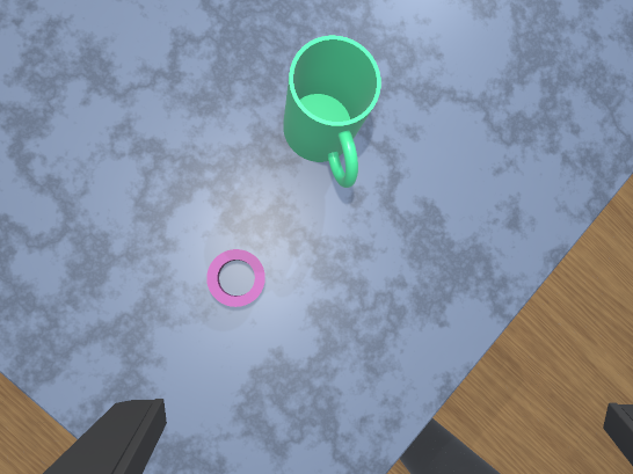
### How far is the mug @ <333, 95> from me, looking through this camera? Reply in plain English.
45.7 cm.

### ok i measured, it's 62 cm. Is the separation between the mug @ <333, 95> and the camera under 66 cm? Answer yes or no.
yes

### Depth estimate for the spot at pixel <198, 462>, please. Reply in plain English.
57.5 cm from the camera.

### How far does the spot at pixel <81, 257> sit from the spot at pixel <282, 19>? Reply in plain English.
I get 38.7 cm.

